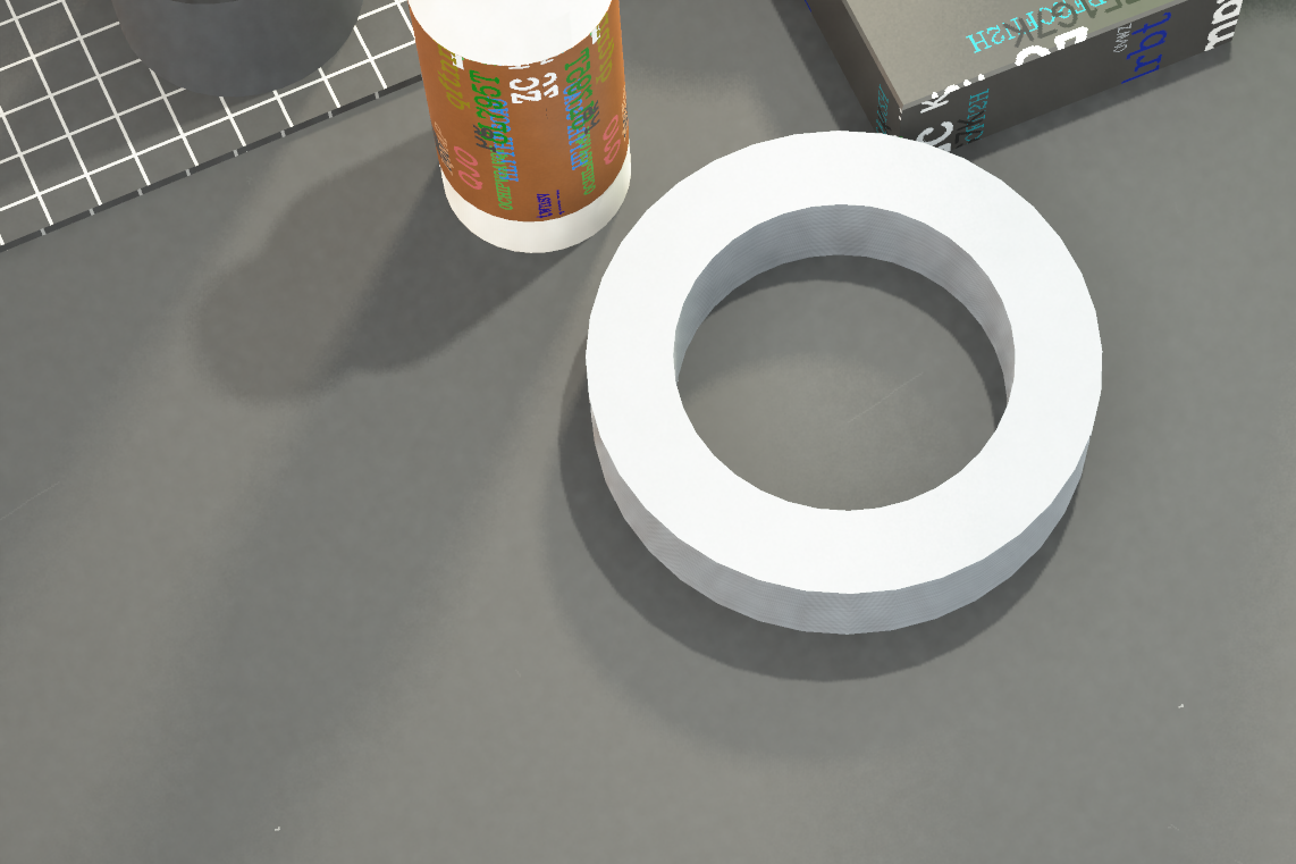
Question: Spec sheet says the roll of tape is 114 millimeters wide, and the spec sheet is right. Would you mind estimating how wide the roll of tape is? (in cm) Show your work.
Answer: Real size = 11.4 cm (given)
So the width is 11.4 cm.
